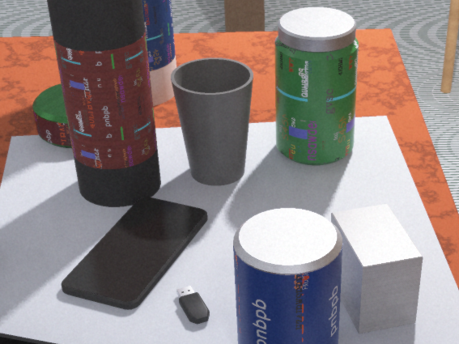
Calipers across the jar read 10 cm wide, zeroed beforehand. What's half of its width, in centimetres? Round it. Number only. 5
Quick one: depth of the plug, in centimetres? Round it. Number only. 96
